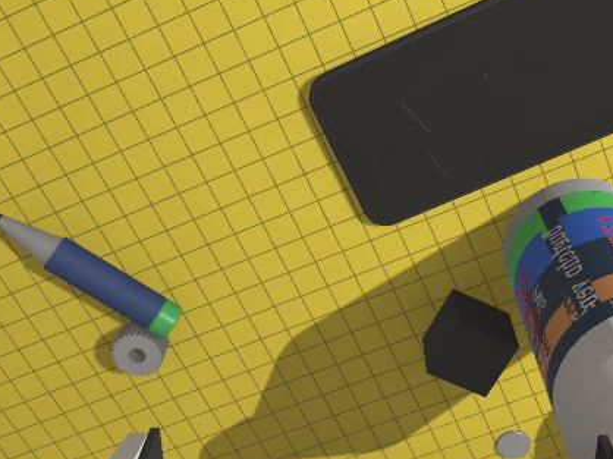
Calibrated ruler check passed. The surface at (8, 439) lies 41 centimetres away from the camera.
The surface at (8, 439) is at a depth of 41 centimetres.
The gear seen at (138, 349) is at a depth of 38 centimetres.
